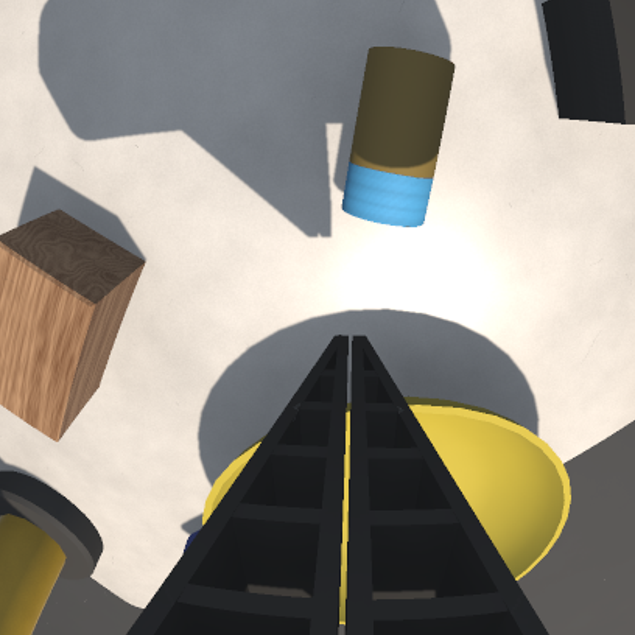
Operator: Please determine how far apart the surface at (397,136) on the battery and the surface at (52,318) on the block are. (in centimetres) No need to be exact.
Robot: 12 centimetres
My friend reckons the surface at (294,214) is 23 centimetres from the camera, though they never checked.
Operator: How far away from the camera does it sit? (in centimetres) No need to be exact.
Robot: 15 centimetres
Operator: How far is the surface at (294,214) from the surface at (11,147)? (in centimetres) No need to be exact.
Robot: 12 centimetres
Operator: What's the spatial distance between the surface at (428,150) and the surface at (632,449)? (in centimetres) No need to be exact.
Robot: 20 centimetres
